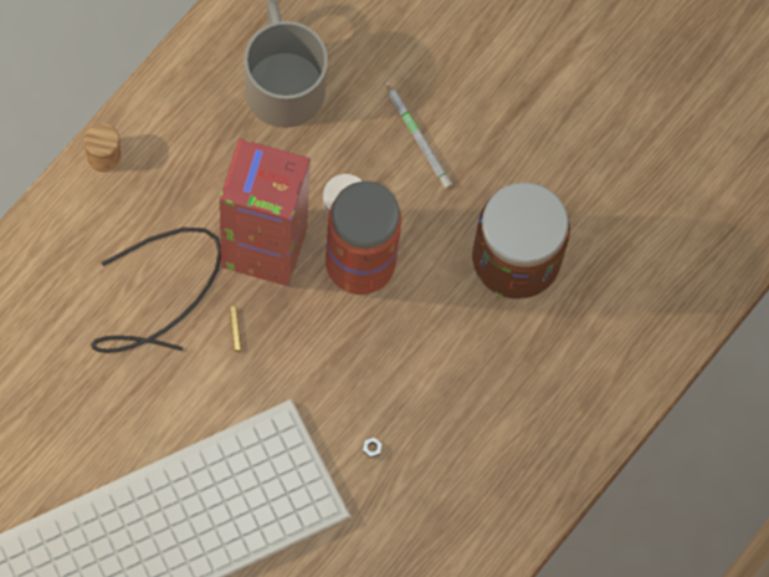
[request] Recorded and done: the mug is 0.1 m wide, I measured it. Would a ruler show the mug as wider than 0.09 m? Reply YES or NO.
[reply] YES
